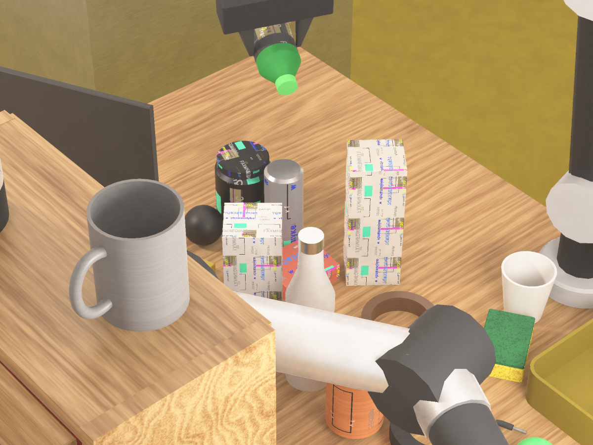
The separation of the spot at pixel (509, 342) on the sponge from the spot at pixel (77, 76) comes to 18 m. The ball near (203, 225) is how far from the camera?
about 1.94 m
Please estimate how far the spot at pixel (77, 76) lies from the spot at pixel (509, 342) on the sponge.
I think there's been a mix-up: it looks like 1.22 m, not 18 m.
